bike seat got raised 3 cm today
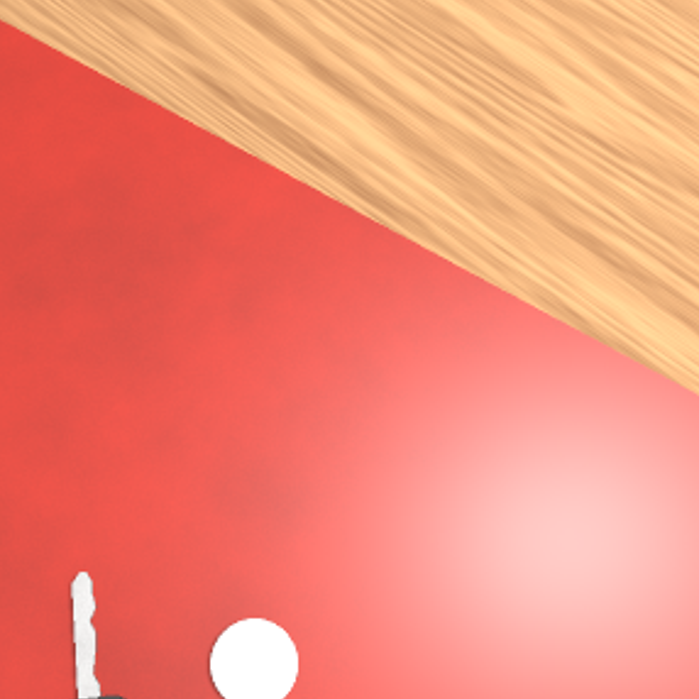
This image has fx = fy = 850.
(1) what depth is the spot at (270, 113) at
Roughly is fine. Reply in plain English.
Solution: The spot at (270, 113) has a depth from the camera of 29 cm.
